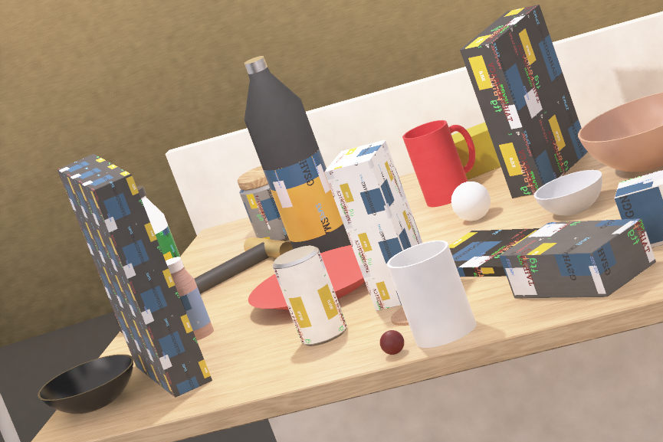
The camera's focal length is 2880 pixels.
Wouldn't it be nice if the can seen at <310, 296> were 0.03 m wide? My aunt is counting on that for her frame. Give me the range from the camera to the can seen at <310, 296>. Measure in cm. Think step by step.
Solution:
Real size ~ 6.6 cm
Opposite edges: (286, 304), (332, 287)
Apparent size = sqrt((332 - 286)**2 + (304 - 287)**2) = 49 px
Distance = focal length * real size / apparent size = 2880 * 6.6 / 49 = 387.9 cm
